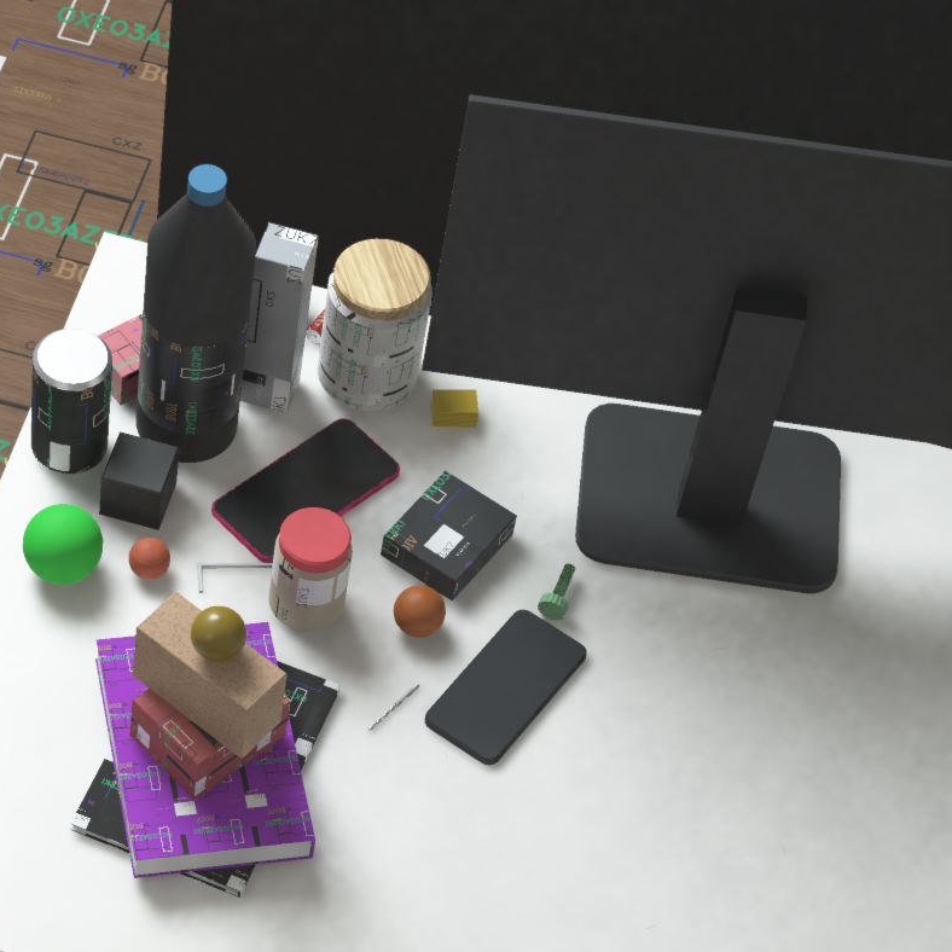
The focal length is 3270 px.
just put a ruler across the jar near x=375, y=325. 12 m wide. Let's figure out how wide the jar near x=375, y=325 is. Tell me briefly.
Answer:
It looks closer to 0.09 m, so I'd double-check that 12 m.
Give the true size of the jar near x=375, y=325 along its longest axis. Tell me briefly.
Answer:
around 0.15 m
